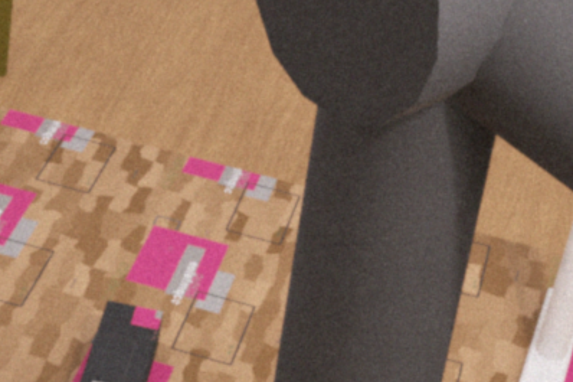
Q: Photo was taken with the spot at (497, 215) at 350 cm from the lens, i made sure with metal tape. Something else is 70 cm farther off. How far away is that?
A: 420 cm.
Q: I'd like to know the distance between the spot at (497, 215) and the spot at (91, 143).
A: 189.9 cm.
